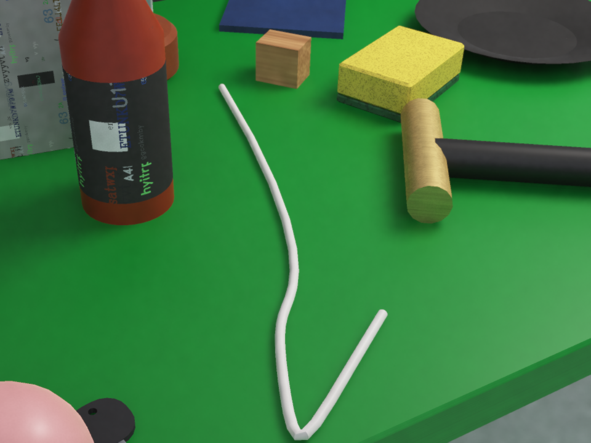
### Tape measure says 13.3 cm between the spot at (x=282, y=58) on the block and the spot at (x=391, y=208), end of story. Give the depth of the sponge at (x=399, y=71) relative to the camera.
44.2 cm

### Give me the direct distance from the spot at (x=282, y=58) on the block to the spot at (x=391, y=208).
13.3 cm

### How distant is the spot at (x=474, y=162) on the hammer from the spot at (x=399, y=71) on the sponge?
8.1 cm

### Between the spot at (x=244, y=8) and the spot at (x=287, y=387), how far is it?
34.3 cm

